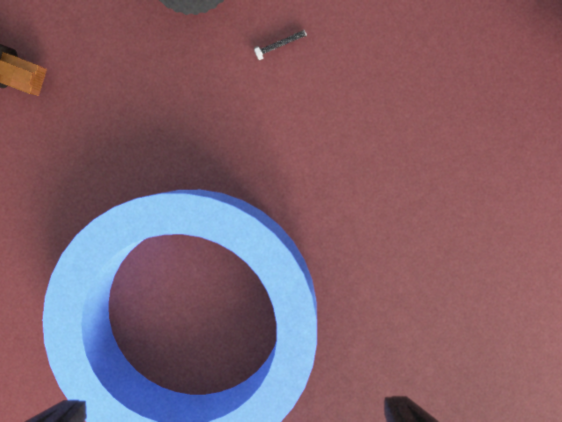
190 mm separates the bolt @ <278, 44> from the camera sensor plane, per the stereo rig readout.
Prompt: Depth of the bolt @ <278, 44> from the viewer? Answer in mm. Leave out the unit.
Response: 190

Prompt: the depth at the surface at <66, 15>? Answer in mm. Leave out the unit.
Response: 198

